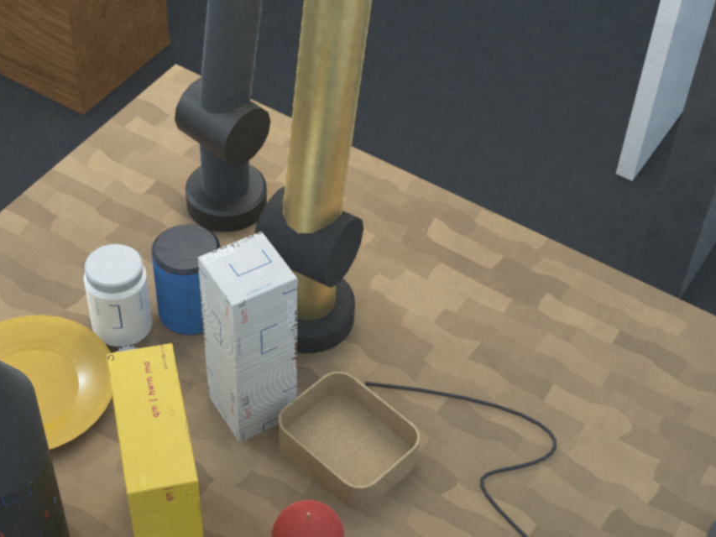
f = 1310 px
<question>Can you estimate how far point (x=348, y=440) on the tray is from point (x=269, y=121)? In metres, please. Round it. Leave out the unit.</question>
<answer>0.4</answer>
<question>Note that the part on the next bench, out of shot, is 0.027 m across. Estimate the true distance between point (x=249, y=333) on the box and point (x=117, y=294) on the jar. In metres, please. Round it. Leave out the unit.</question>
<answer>0.2</answer>
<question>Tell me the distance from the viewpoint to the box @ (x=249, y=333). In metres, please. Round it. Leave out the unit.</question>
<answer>1.3</answer>
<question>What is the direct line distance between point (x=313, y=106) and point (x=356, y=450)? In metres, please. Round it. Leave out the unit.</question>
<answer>0.4</answer>
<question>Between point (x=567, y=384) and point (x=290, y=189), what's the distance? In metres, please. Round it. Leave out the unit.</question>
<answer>0.4</answer>
